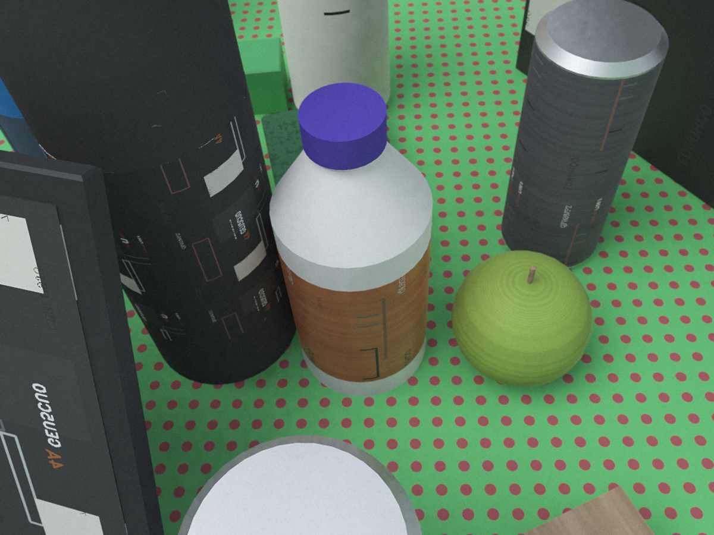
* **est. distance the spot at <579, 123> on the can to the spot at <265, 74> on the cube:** 22.1 centimetres.
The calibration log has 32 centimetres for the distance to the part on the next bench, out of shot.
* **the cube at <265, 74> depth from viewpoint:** 43.4 centimetres.
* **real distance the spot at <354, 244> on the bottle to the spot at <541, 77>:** 11.3 centimetres.
